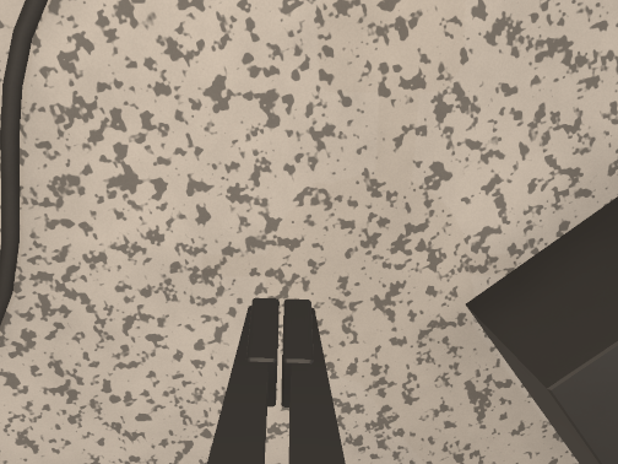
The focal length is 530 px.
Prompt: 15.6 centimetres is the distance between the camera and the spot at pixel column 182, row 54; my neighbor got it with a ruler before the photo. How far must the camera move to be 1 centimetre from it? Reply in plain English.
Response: It works out to 14.6 centimetres.

